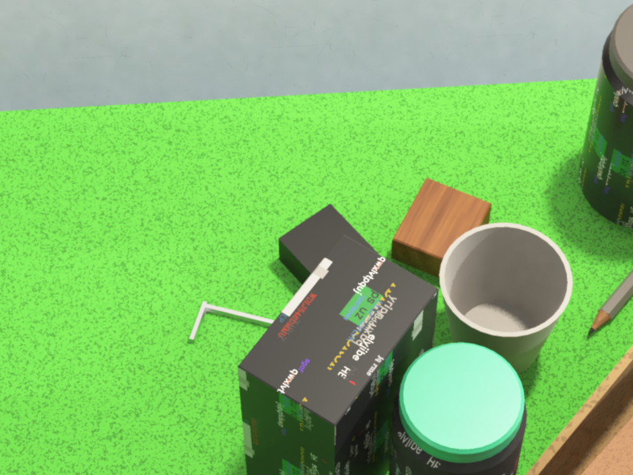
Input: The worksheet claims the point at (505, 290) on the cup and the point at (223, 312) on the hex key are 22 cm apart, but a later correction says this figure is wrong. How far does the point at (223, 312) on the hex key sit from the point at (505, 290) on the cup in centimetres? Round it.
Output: 18
